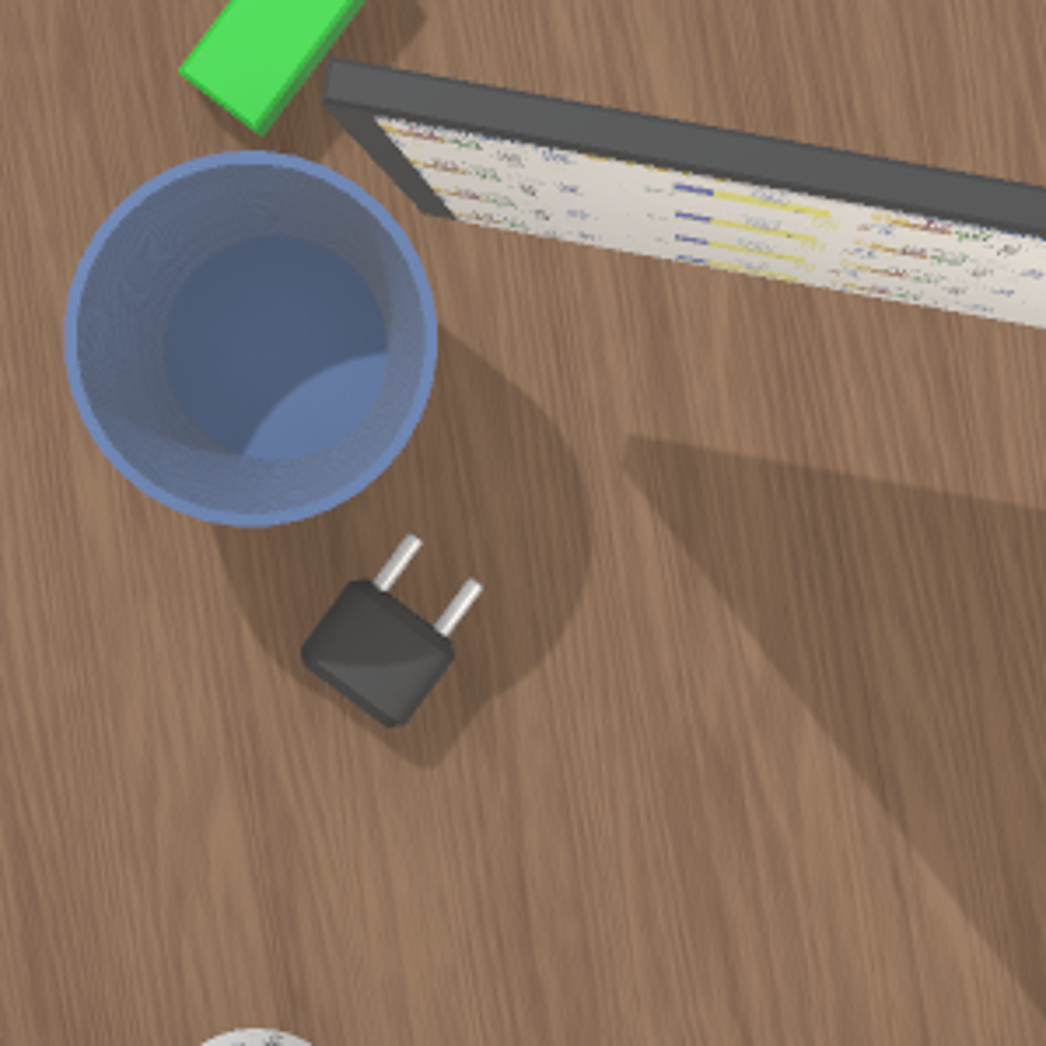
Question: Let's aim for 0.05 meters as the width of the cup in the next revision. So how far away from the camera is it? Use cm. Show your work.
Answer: Physical size ≈ 8.8 cm
Edge pixels: (64, 337), (435, 337)
Size in the image = 435 − 64 = 371 px
Focal length ≈ 5200 px
Distance from the camera = focal length × physical size / size in the image = 5200 × 8.8 / 371 = 123.3 cm
